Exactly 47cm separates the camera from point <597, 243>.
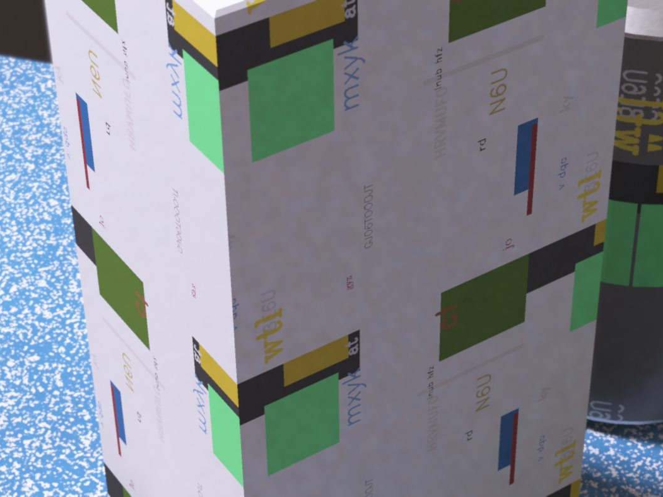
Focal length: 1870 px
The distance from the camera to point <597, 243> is 47cm.
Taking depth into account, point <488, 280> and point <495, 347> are 2.4cm apart.
